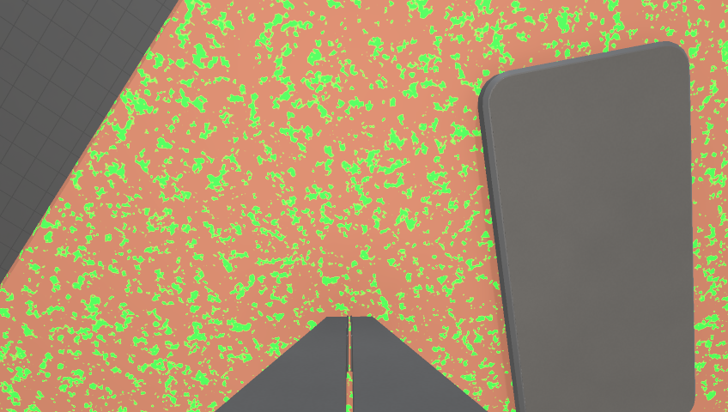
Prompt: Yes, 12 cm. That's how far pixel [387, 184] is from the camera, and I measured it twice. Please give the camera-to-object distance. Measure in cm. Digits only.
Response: 12

